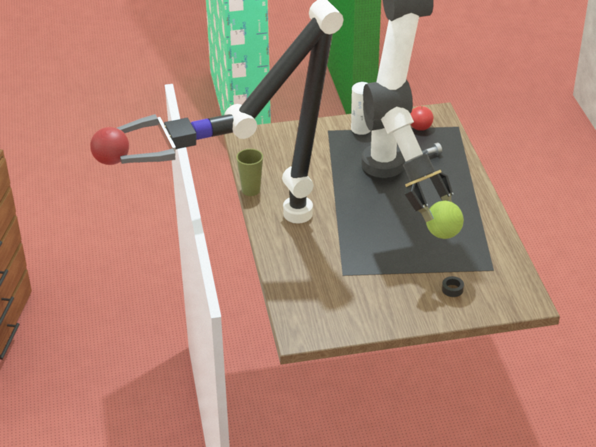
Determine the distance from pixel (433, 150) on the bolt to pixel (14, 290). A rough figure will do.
about 1.4 m
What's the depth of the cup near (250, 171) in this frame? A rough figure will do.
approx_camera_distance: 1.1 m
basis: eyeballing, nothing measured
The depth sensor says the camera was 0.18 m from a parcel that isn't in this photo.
about 3 m
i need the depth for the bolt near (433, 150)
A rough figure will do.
about 3.1 m
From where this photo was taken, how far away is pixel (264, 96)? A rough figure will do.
about 2.7 m
